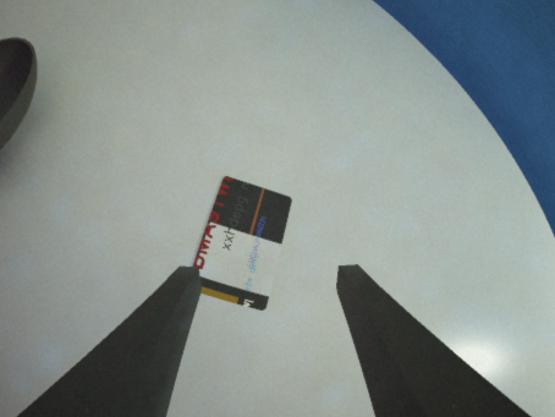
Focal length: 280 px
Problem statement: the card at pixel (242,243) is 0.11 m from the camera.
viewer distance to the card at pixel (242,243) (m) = 0.11
